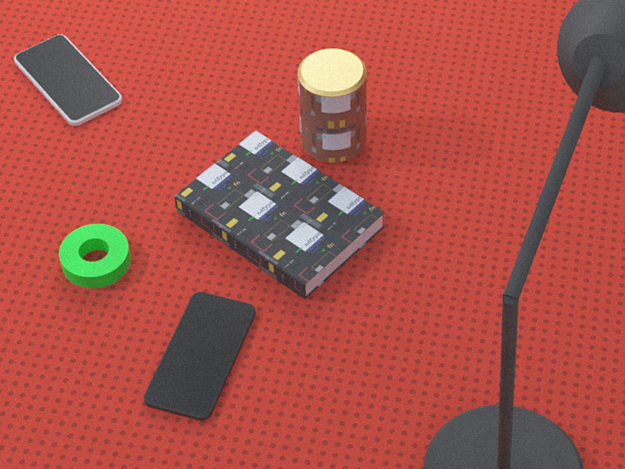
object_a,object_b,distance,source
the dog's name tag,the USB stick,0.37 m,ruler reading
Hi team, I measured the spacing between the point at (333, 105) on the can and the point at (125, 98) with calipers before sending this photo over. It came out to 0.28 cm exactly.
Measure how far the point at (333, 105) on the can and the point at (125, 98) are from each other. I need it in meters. I think there's been a mix-up: it looks like 0.28 m, not 0.28 cm.
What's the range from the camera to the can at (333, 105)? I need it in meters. about 1.52 m
